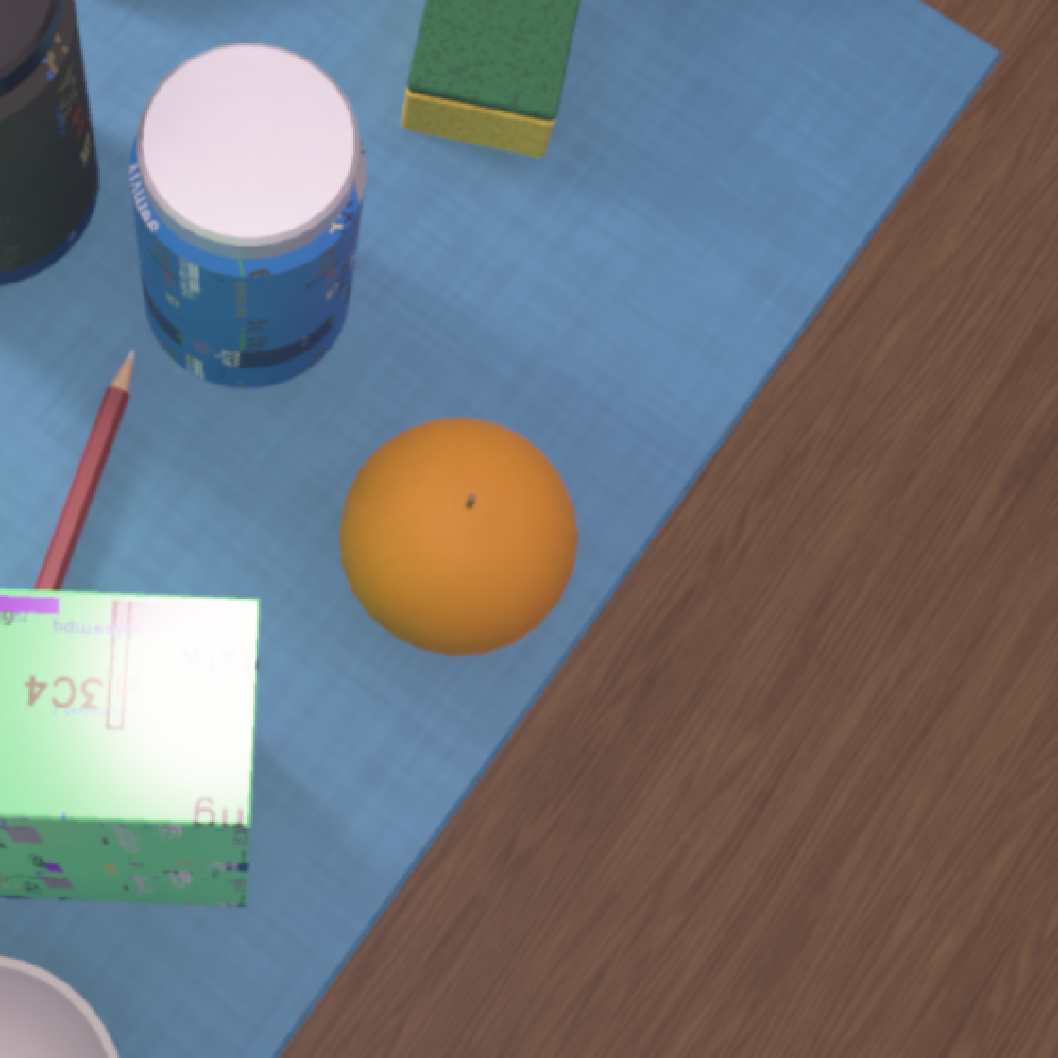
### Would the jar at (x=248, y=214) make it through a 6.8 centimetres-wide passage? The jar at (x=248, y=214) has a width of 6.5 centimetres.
yes

